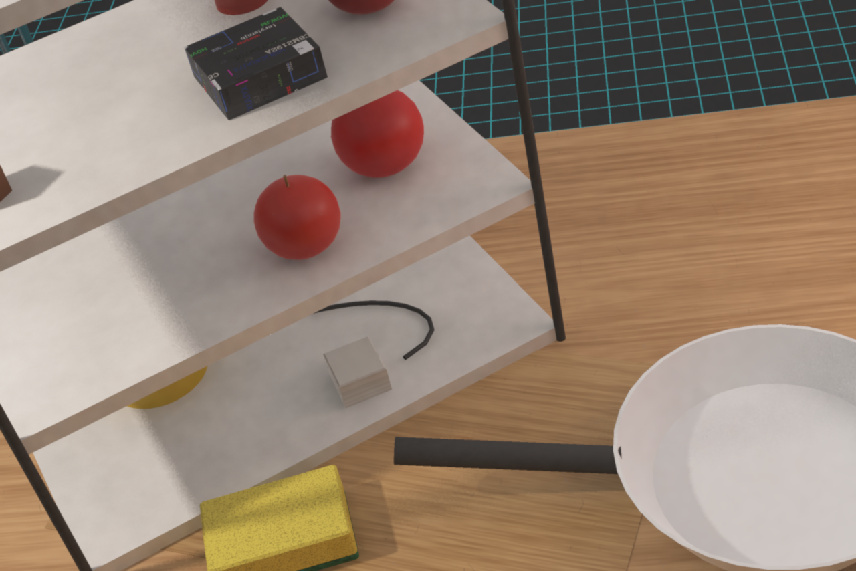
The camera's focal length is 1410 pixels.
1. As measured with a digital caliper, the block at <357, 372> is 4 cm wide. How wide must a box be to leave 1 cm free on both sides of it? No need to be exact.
6 cm
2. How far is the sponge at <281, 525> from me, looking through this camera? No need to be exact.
98 cm
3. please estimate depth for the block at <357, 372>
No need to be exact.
107 cm
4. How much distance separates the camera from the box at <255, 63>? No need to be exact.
88 cm
